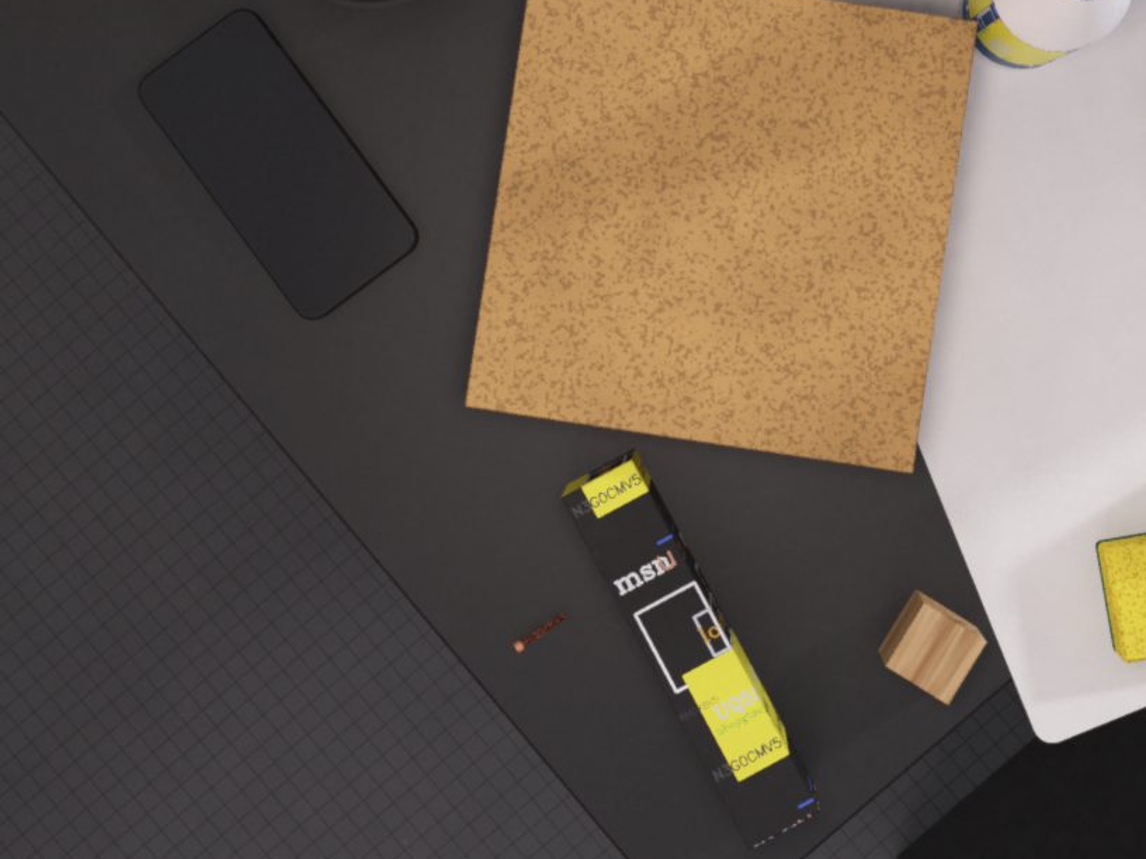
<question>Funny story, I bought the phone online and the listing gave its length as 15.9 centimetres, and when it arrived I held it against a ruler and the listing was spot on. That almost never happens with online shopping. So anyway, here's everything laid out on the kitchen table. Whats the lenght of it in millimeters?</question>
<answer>159 mm</answer>
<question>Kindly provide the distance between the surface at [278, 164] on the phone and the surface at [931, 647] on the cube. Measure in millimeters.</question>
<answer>Approx. 423 mm</answer>
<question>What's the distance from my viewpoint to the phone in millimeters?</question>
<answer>Approx. 996 mm</answer>
